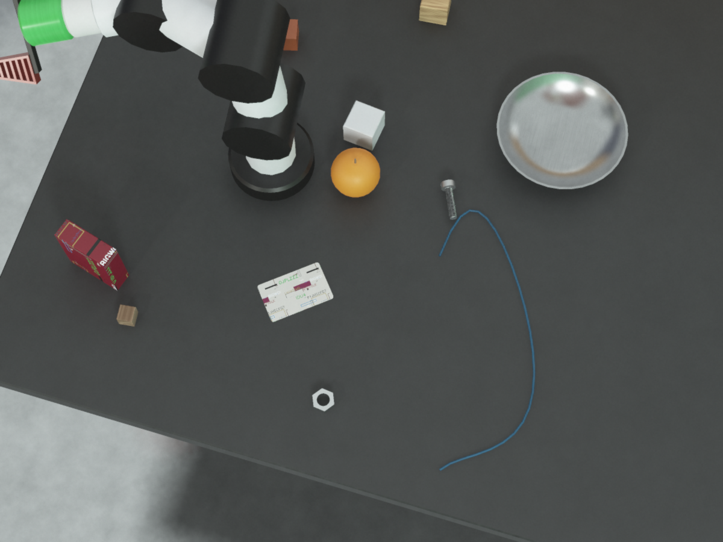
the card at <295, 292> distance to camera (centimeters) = 164
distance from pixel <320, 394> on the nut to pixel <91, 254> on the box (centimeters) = 33
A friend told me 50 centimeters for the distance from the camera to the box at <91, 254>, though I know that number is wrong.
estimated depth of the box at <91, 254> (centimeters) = 156
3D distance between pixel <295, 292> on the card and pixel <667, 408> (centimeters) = 49
